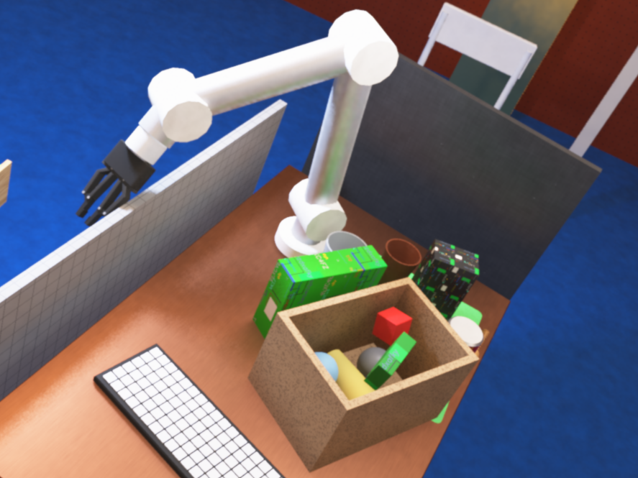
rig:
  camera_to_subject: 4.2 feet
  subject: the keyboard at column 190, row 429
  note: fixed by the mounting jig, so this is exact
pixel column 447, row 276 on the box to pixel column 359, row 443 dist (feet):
1.3
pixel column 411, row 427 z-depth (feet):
4.8
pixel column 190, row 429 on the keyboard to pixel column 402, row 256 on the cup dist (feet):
2.1
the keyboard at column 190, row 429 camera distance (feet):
4.2
